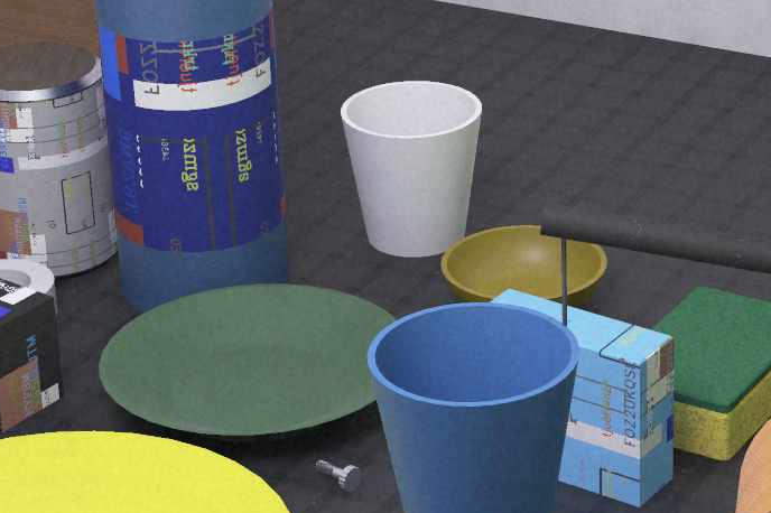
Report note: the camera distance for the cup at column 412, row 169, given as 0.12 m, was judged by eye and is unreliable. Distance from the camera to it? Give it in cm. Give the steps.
Real size ≈ 6.4 cm
Opposite edges: (353, 169), (473, 169)
Size in the image = 473 - 353 = 120 px
Focal length ≈ 2700 px
Distance from the camera = focal length · real size / size in the image = 2700 · 6.4 / 120 = 144.0 cm
